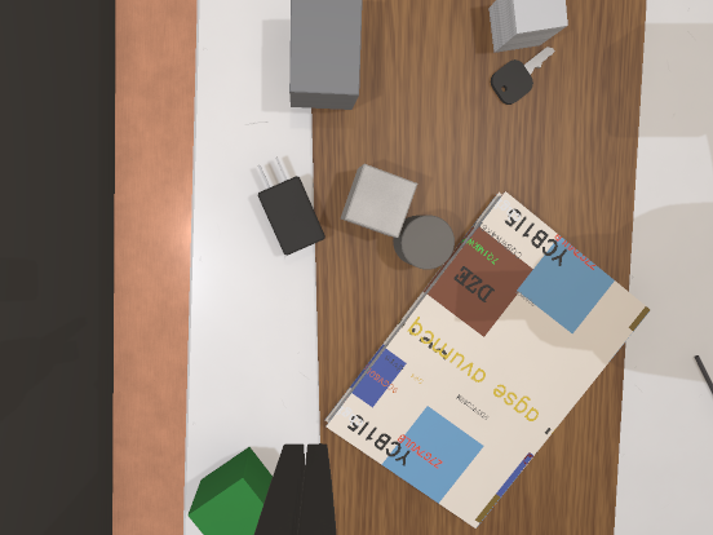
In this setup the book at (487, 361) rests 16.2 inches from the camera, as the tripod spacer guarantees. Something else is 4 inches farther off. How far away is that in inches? 20.2 inches
